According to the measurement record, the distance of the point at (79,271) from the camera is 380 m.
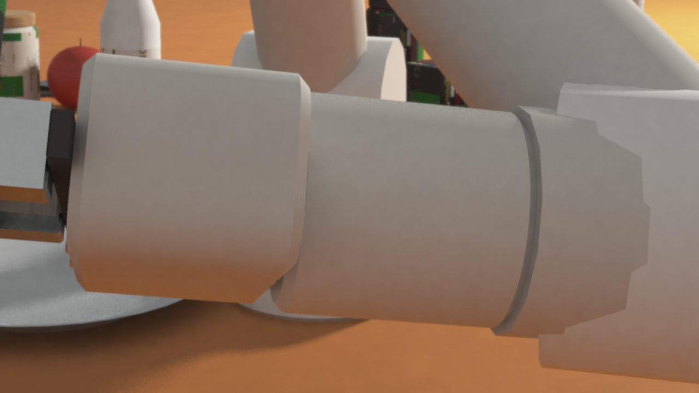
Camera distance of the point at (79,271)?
About 379 mm, going by the photo. Is 380 m a typo?
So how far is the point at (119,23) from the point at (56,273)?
Approximately 401 mm
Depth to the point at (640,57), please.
Approximately 438 mm
